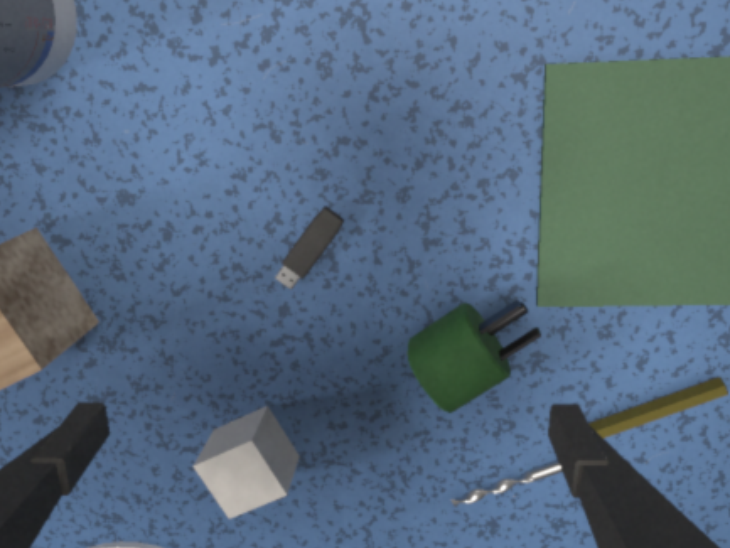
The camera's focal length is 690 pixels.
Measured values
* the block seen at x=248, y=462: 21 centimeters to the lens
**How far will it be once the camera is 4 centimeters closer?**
17 centimeters

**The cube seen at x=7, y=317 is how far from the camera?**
18.7 centimeters

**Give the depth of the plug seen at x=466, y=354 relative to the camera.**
18.7 centimeters

